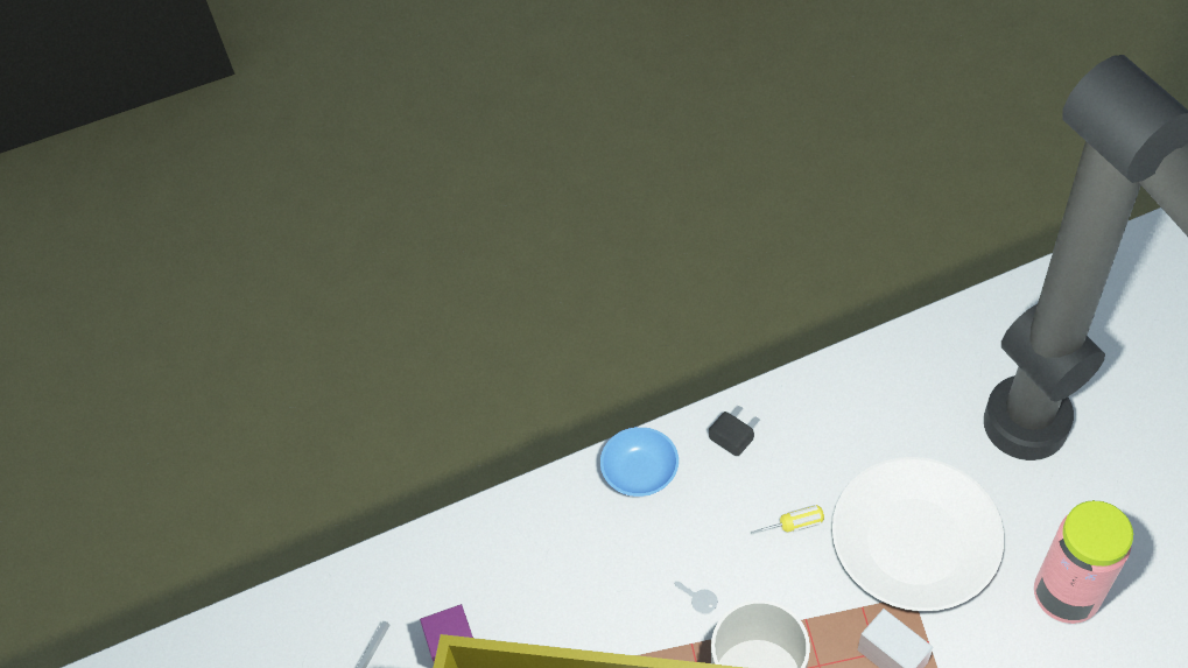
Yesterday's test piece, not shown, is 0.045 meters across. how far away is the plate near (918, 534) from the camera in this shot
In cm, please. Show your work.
Physical span ≈ 16.6 cm
Edges: (832, 533), (1003, 533)
Apparent span = 1003 - 832 = 171 px
Focal length ≈ 1440 px
Depth = focal length * physical span / apparent span = 1440 * 16.6 / 171 = 139.8 cm
